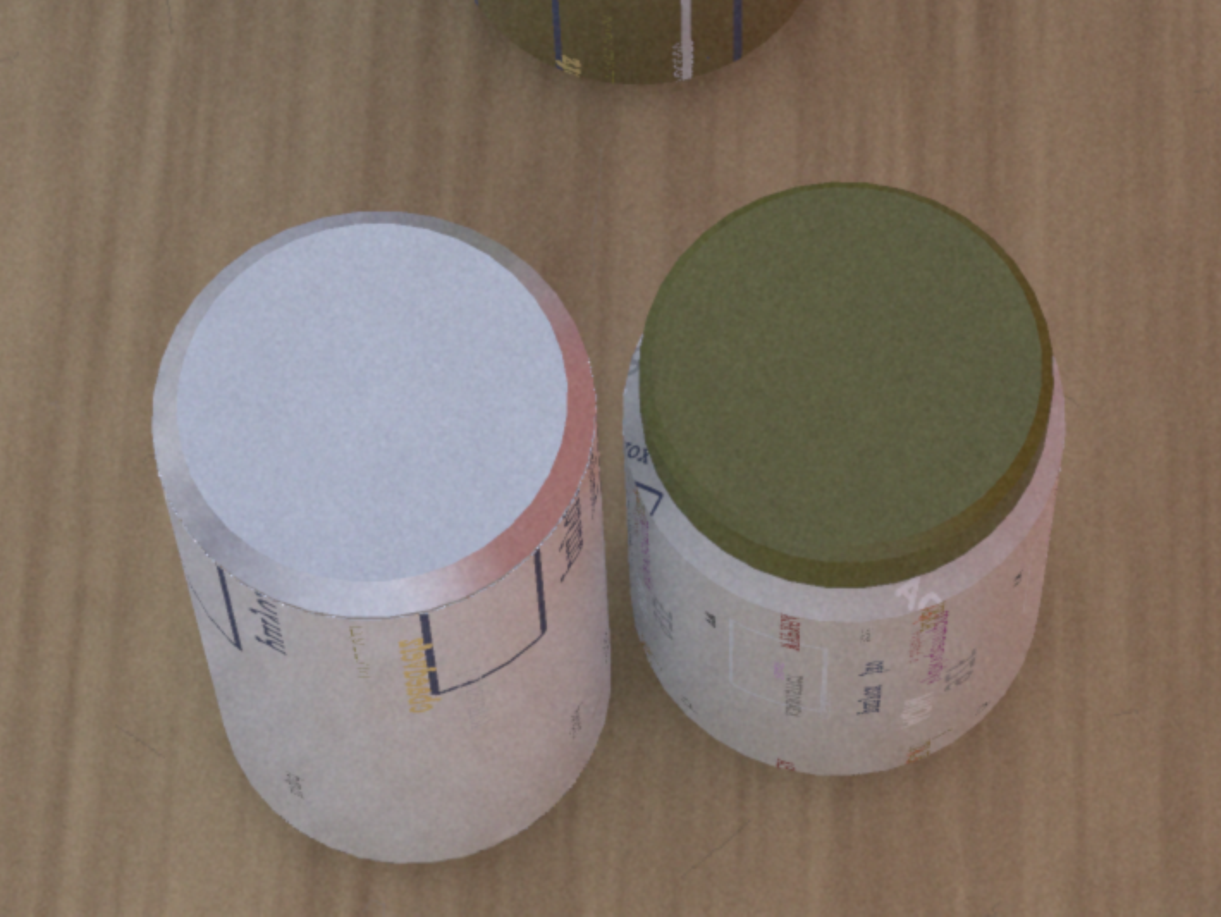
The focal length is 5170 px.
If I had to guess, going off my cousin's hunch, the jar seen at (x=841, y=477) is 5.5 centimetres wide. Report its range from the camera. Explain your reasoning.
Actual size ≈ 6.8 cm
Edge pixels: (625, 479), (1058, 479)
Apparent size = 1058 − 625 = 433 px
Distance = focal length × actual size ÷ apparent size = 5170 × 6.8 ÷ 433 = 81.2 cm
